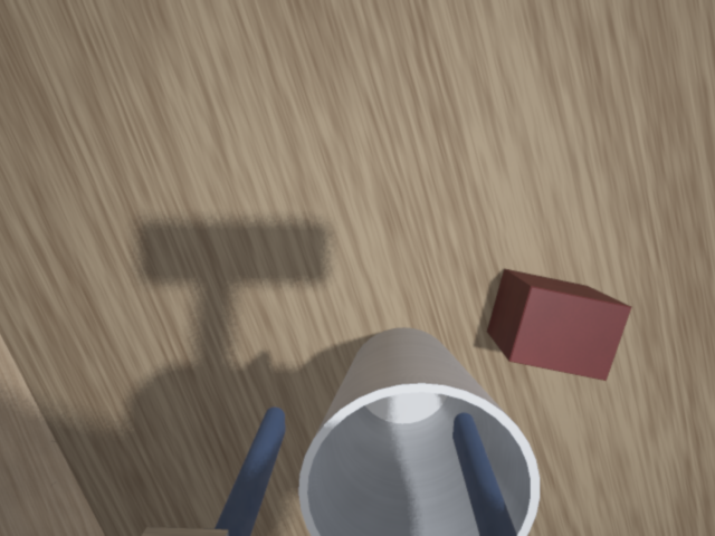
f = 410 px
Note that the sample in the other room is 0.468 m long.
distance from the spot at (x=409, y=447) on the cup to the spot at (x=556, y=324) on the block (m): 0.098
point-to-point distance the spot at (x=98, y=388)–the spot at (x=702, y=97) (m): 0.351
